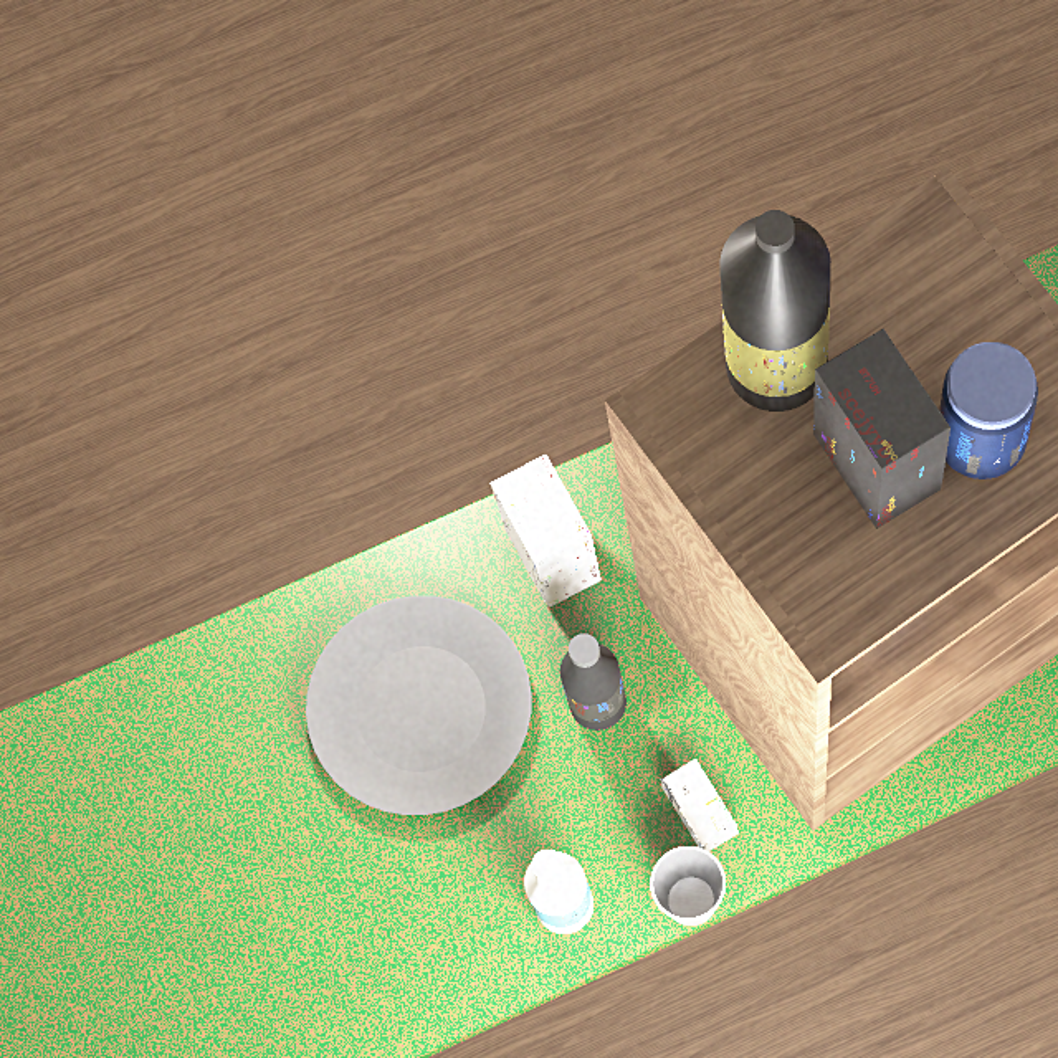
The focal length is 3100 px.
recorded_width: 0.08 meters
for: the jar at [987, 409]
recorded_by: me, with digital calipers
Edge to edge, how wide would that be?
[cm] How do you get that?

True size = 8.0 cm (as stated)
Answer: 8.0 cm
